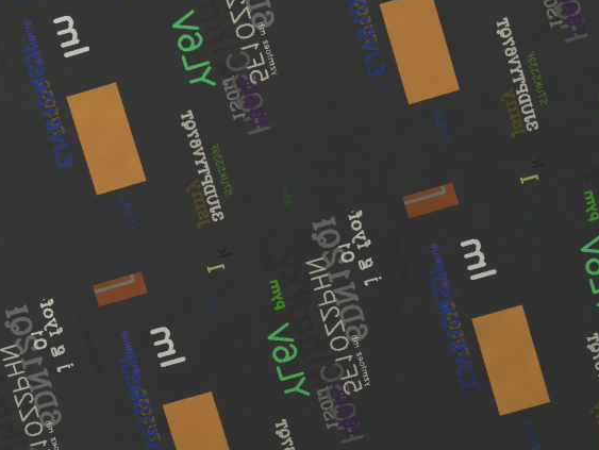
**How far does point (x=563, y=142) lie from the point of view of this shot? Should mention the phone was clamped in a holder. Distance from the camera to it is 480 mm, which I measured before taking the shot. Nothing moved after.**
It's 480 mm, as stated.

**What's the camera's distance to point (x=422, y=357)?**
The camera is 488 mm from point (x=422, y=357).

